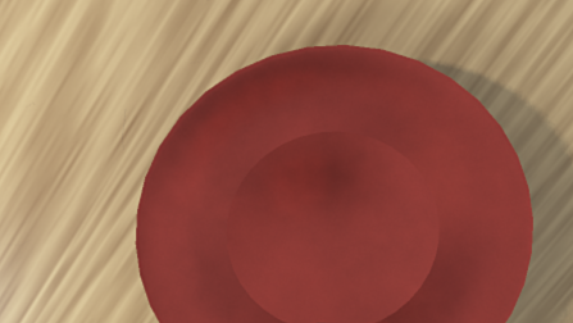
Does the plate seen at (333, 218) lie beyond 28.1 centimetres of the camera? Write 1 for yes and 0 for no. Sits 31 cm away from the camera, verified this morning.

1

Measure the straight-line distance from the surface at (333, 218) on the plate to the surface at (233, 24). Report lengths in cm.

13.2 centimetres

